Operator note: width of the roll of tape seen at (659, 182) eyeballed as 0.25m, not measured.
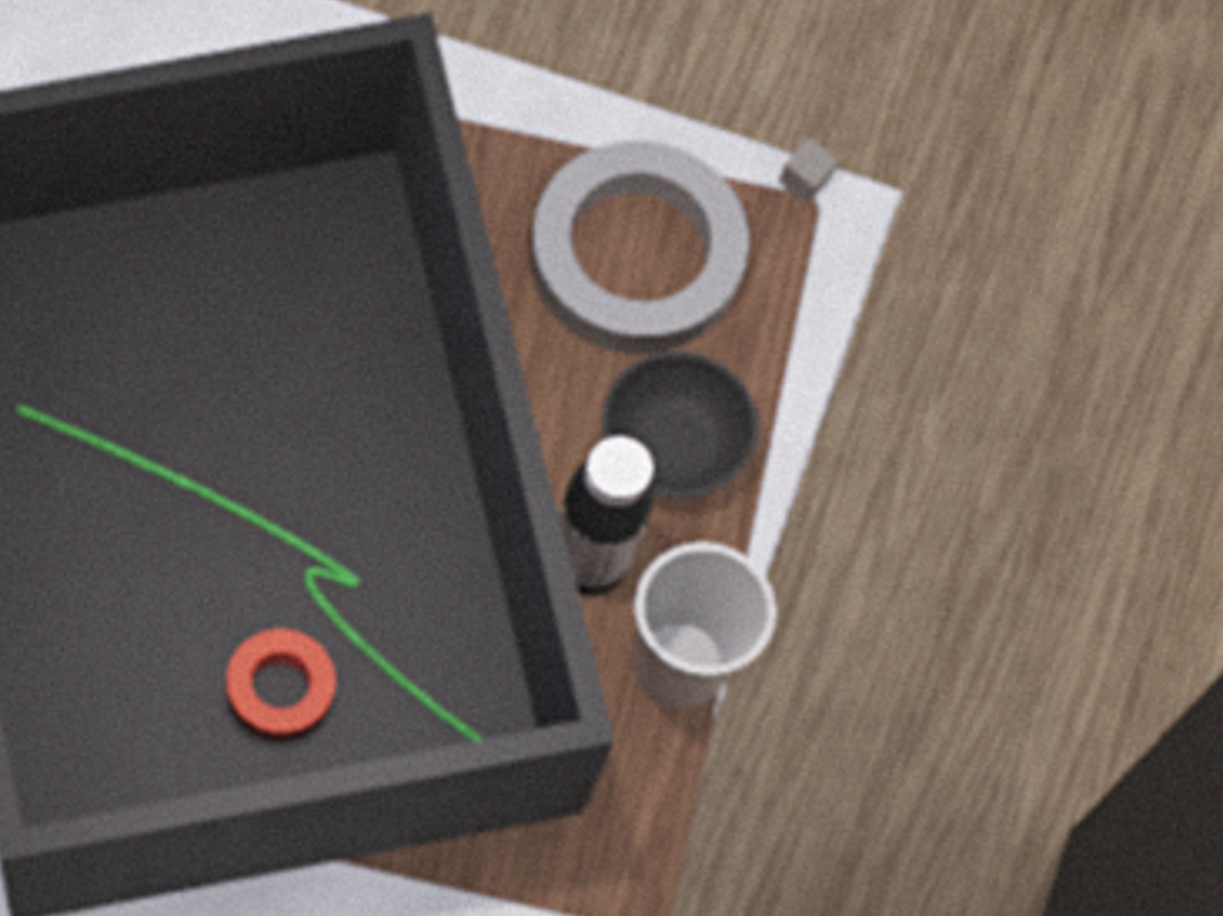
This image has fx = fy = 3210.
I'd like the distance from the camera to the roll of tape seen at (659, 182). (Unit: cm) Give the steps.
Physical size ≈ 11.0 cm
Edges: (540, 214), (736, 280)
Size in the image = sqrt((736 - 540)^2 + (280 - 214)^2) = 207 px
Depth = focal length * physical size / size in the image = 3210 * 11.0 / 207 = 170.6 cm
